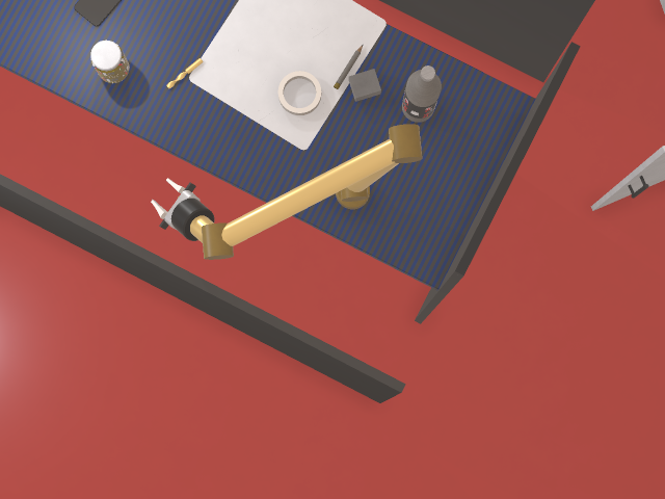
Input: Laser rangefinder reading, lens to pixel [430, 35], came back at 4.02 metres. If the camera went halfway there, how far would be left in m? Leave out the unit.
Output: 2.01
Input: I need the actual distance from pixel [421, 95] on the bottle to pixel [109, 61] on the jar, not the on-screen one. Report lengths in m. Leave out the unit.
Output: 0.7
